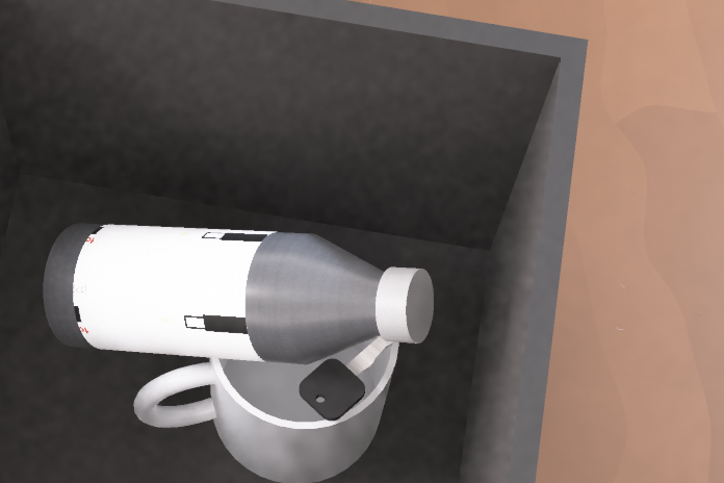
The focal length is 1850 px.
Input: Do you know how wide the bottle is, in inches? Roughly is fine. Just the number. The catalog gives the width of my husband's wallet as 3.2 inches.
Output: 2
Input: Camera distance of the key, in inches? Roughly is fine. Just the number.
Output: 31
